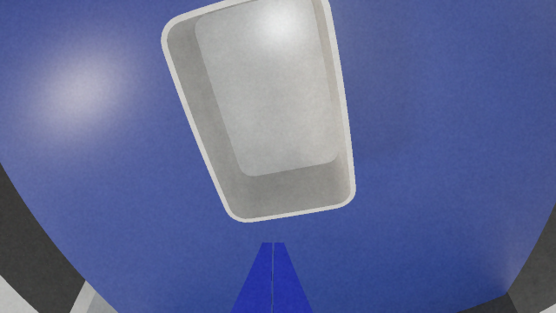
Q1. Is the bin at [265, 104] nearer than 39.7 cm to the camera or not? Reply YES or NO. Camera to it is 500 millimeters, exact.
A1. NO

